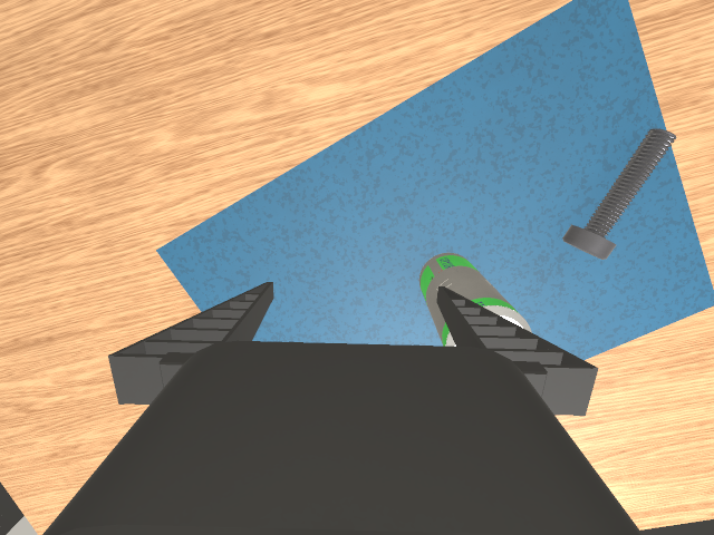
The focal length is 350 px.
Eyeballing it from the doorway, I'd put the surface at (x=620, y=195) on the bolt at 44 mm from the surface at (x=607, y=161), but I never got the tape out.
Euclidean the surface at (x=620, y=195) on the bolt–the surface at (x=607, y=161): 38 mm
